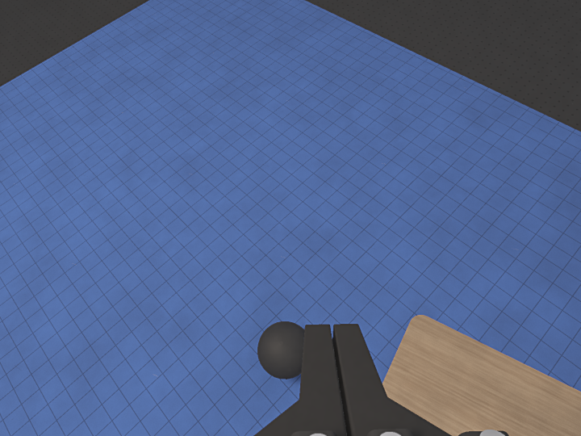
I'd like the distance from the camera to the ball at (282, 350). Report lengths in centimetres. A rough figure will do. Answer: 38
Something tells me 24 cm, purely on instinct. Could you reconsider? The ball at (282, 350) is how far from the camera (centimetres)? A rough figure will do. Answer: 38
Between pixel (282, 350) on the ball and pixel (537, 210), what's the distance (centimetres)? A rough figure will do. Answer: 36
